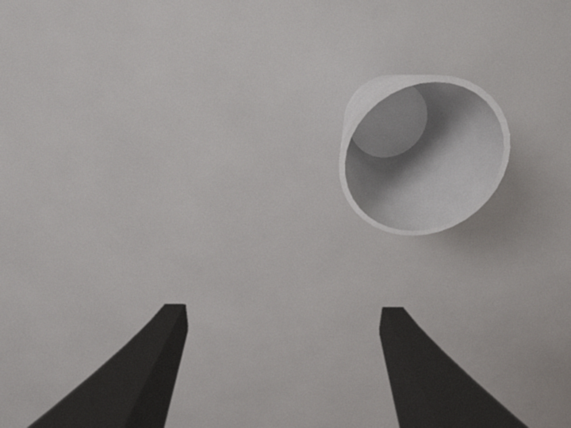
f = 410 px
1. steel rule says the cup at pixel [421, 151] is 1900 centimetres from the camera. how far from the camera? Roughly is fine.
About 28 centimetres, going by the photo. Is 1900 centimetres a typo?
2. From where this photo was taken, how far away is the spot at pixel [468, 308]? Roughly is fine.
36 centimetres
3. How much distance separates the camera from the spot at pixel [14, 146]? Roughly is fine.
30 centimetres
